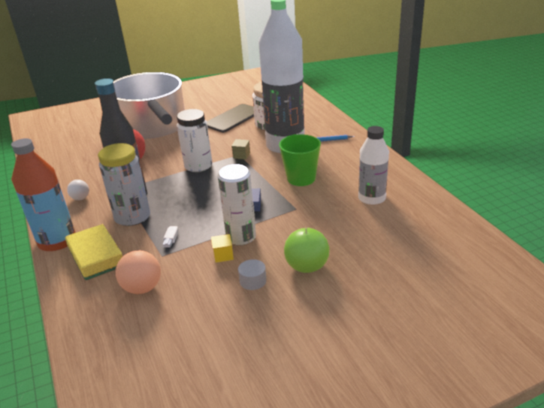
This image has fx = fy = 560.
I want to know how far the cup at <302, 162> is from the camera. 1.093 m
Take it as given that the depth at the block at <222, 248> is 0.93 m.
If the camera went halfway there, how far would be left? 0.465 m
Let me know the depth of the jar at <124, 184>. 0.993 m
